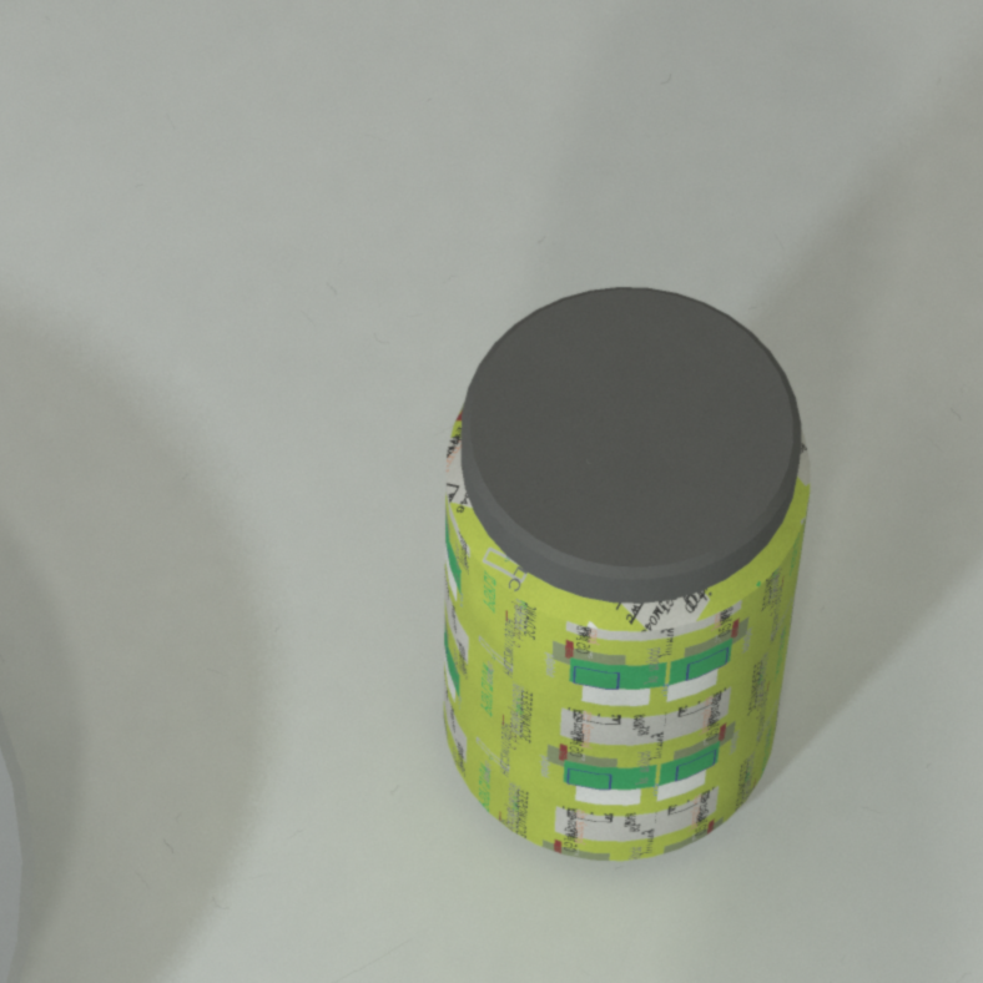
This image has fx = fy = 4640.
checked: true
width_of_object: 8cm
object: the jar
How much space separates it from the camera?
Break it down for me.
True span ~ 8.0 cm, as given
Opposite edges: (446, 572), (797, 575)
Span in the image = sqrt((797 - 446)**2 + (575 - 572)**2) = 351 px
Distance = focal length * true span / span in the image = 4640 * 8.0 / 351 = 105.8 cm
